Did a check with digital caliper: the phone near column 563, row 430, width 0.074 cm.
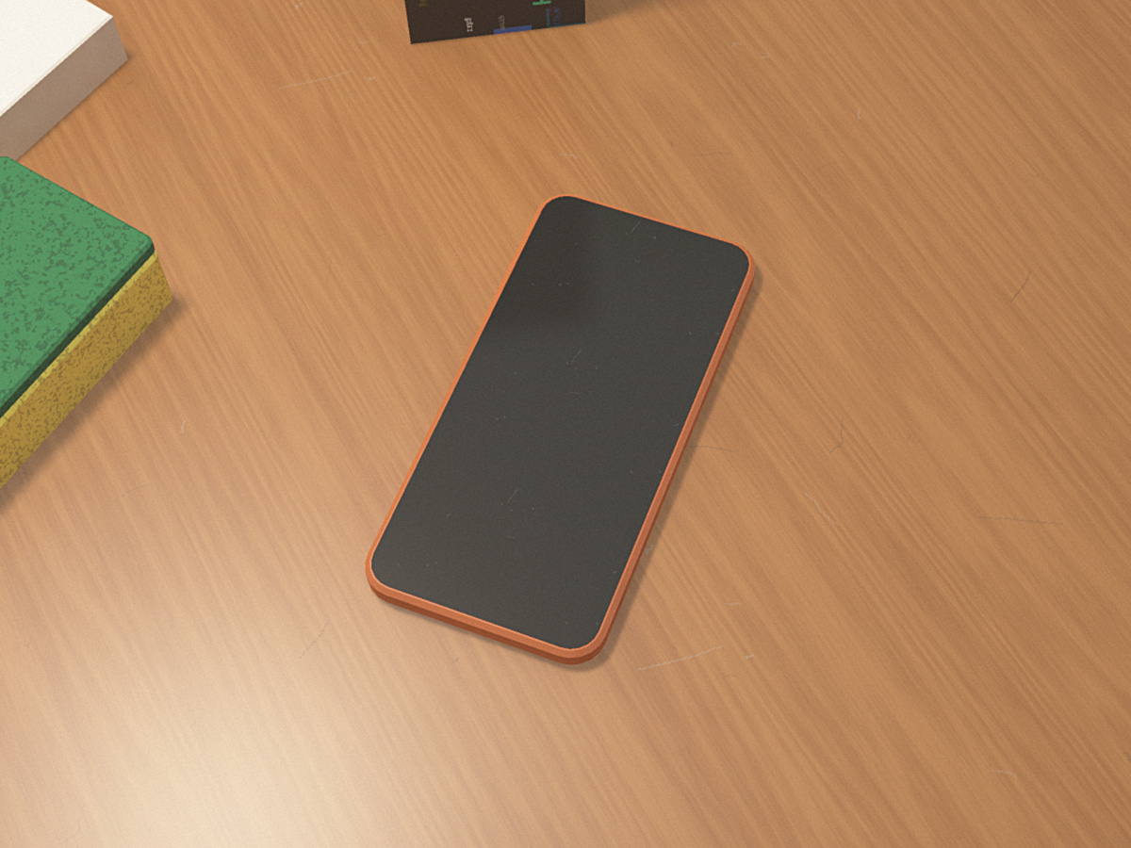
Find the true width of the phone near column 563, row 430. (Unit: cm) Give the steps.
0.074 cm can't be right, so I'll go by the picture.
Distance ~ 55.7 cm
Edges: (455, 378), (676, 469)
Span in pixels = sqrt((676 - 455)**2 + (469 - 378)**2) = 239 px
Focal length ~ 1850 px
Actual span = distance * span in pixels / focal length = 55.7 * 239 / 1850 = 7.2 cm
